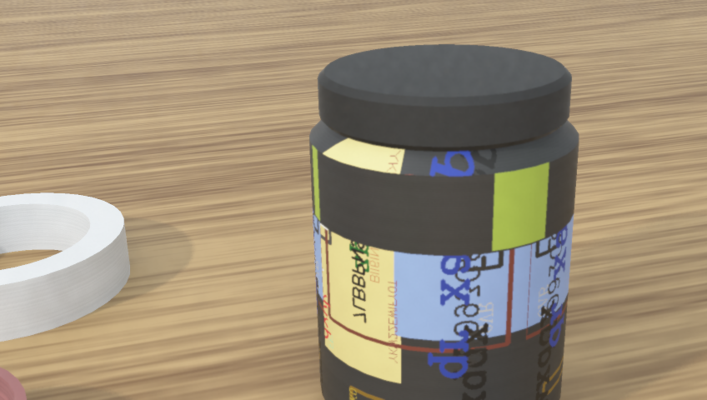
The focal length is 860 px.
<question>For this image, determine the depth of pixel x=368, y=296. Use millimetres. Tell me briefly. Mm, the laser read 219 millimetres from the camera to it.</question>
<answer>219 millimetres.</answer>
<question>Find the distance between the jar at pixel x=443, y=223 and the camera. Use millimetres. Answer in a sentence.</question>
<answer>That's 204 millimetres.</answer>
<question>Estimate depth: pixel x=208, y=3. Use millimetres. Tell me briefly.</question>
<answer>Depth: 1052 millimetres.</answer>
